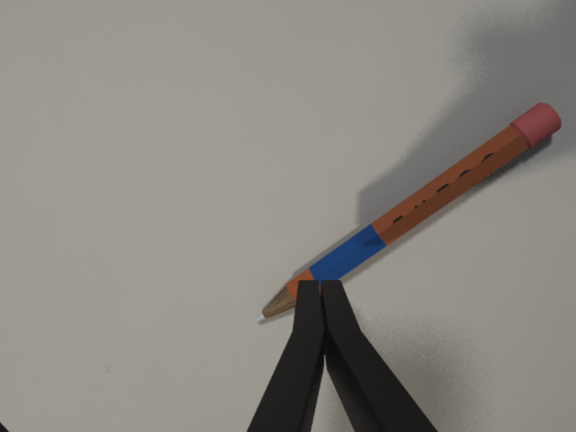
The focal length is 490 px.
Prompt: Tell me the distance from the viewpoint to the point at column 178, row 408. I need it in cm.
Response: 19 cm

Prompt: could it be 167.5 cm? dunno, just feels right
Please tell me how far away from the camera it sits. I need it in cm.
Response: 19 cm

